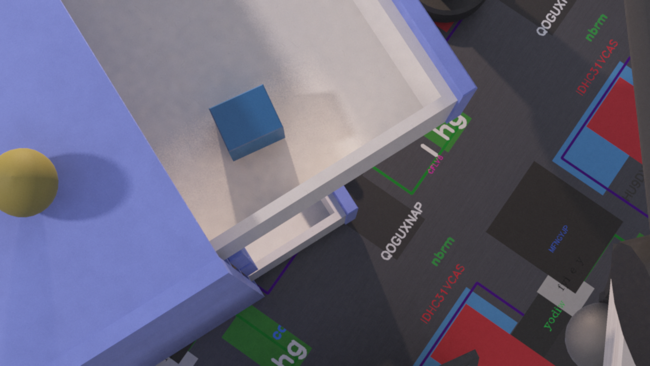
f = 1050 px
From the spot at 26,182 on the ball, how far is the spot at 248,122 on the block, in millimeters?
171 millimetres
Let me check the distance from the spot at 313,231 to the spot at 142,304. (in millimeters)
369 millimetres
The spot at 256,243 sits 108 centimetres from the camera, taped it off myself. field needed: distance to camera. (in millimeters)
1080 millimetres
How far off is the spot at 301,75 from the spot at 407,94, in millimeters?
80 millimetres
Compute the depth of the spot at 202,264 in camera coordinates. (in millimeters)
662 millimetres
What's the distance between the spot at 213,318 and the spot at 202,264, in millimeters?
295 millimetres
